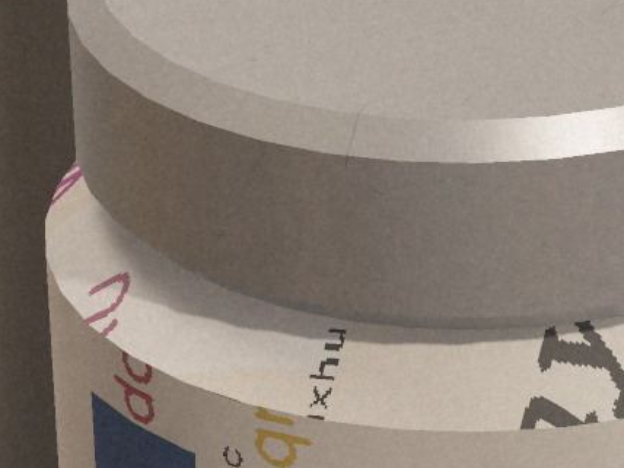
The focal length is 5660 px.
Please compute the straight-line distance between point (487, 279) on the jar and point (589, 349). Around 0.4 inches, point to point.
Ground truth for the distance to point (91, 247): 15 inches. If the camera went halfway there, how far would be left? It works out to 7.5 inches.
